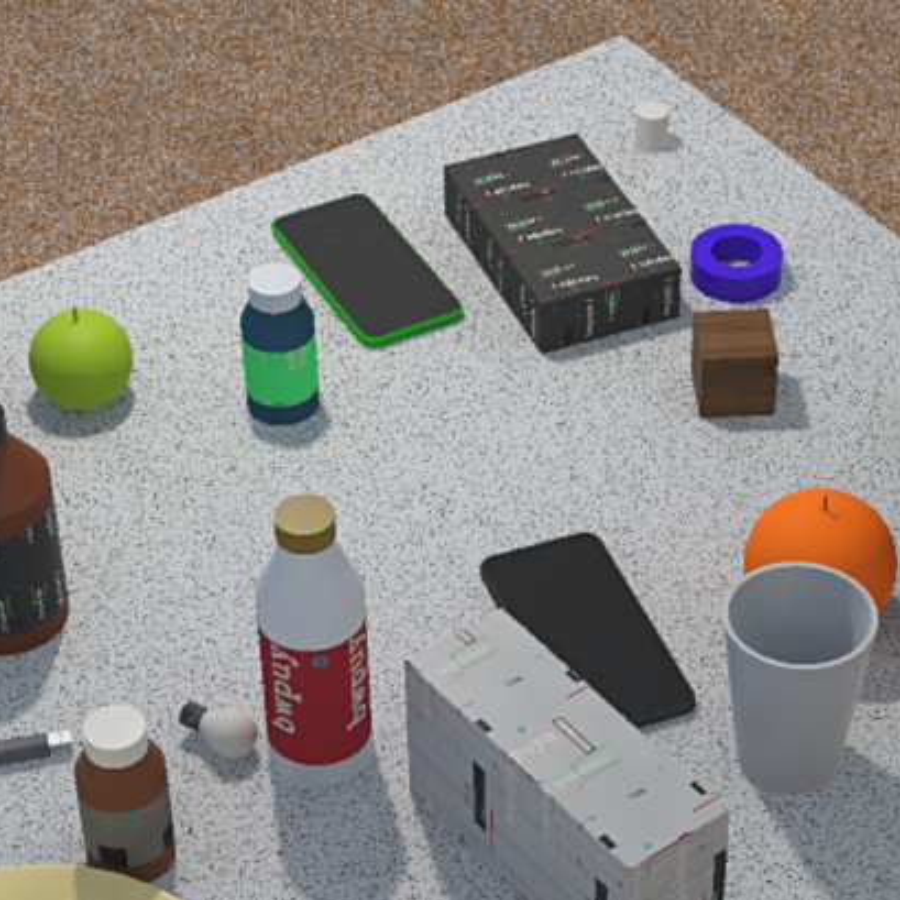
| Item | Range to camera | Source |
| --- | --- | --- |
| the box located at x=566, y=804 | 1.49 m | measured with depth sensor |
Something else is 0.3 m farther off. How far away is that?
1.79 m.
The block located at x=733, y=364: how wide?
0.05 m.
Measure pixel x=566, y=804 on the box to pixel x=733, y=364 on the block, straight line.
0.44 m.
